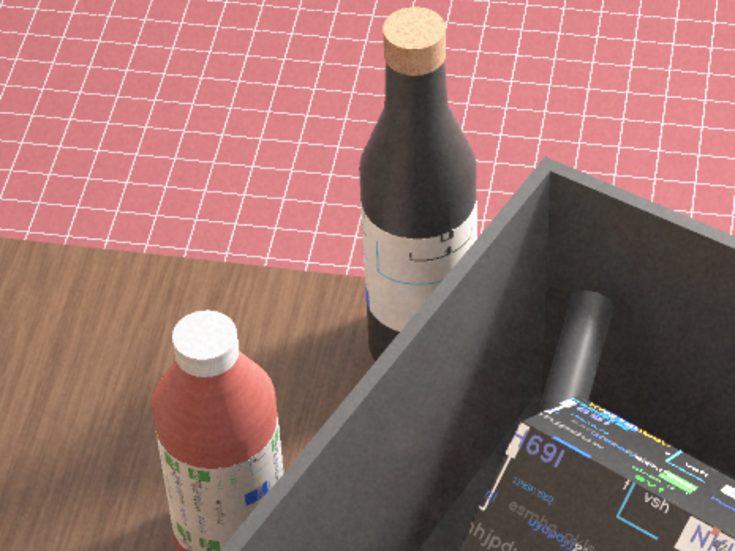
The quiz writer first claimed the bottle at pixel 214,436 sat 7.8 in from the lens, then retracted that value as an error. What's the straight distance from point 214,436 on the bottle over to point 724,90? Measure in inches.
52.2
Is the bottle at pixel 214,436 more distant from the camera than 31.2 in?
Yep.
